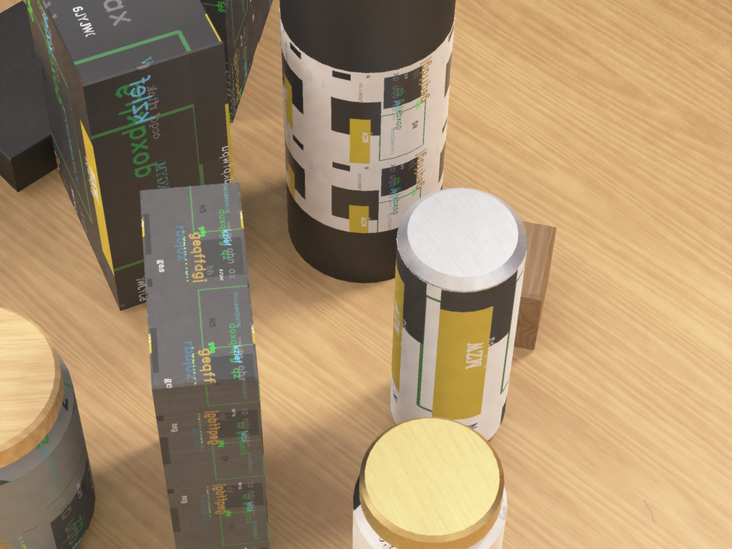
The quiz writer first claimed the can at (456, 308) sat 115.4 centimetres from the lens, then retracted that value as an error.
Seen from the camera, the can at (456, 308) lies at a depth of 74.1 centimetres.
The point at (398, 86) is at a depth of 78.3 centimetres.
